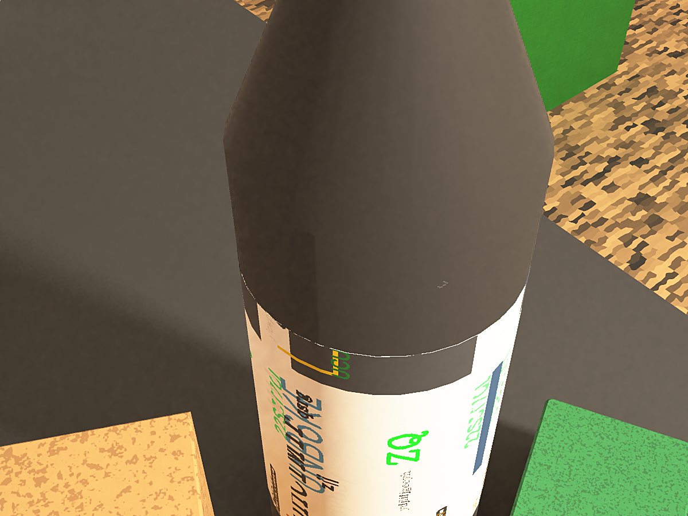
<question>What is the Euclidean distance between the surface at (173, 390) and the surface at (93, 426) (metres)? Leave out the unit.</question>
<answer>0.036</answer>
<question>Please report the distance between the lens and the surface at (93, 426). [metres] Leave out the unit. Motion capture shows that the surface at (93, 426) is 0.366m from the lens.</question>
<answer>0.366</answer>
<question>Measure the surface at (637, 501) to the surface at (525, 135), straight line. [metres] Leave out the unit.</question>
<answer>0.176</answer>
